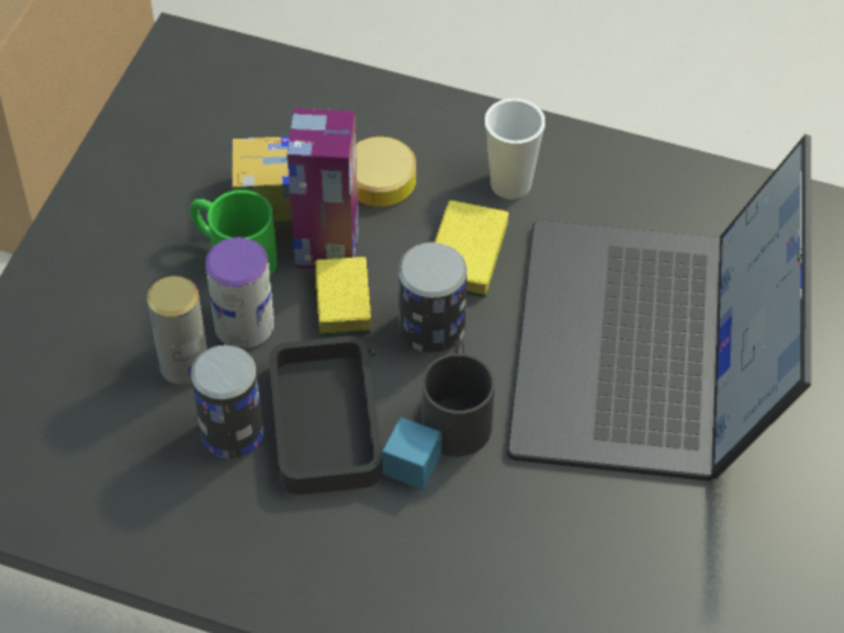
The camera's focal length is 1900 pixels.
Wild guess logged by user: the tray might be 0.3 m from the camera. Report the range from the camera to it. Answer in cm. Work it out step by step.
Real size ≈ 10.5 cm
Endpoints: (276, 420), (375, 410)
Apparent size = √((375 − 276)² + (420 − 410)²) = 100 px
Depth = focal length × real size / apparent size = 1900 × 10.5 / 100 = 199.5 cm
